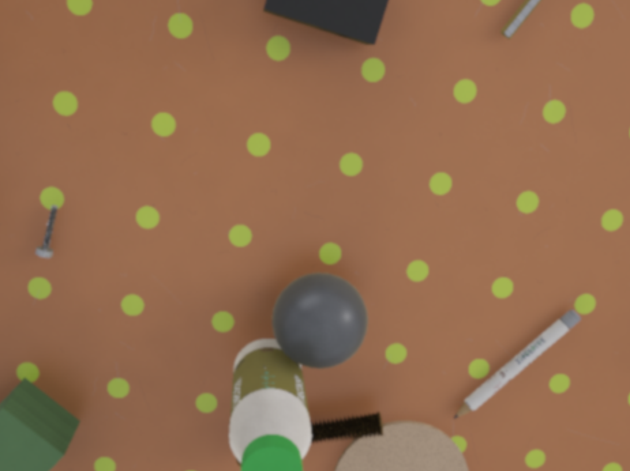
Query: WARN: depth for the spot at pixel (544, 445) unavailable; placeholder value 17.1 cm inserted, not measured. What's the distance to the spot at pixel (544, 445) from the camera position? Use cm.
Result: Roughly 52.8 cm
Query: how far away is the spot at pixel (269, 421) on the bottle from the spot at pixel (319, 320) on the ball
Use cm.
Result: Roughly 6.8 cm
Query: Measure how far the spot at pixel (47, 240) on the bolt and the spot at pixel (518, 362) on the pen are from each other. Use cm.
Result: Roughly 30.1 cm
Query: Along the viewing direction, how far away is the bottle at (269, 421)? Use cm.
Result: Roughly 39.5 cm
